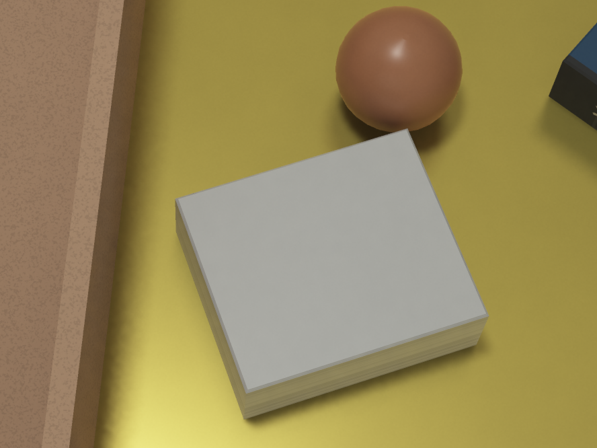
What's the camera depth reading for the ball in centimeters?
54.6
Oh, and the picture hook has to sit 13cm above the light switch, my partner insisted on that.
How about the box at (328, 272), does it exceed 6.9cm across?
yes
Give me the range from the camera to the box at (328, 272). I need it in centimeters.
53
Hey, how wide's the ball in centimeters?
4.2
